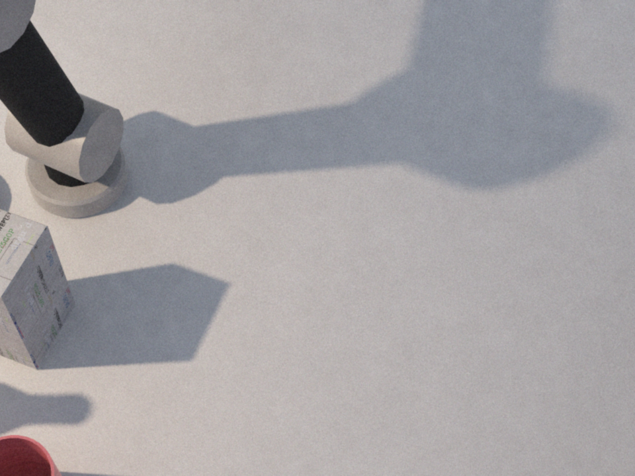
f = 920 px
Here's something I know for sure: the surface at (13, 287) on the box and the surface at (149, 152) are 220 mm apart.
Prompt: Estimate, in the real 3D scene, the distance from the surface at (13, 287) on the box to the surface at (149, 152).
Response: As the crow flies, the surface at (13, 287) on the box to the surface at (149, 152) is 220 mm.

